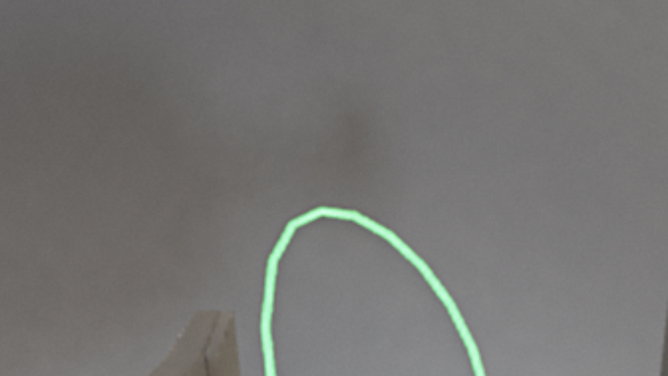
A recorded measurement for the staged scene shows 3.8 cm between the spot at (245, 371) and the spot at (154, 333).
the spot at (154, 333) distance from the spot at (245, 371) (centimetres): 3.8
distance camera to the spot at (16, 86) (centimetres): 35.8
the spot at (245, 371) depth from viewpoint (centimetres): 32.6
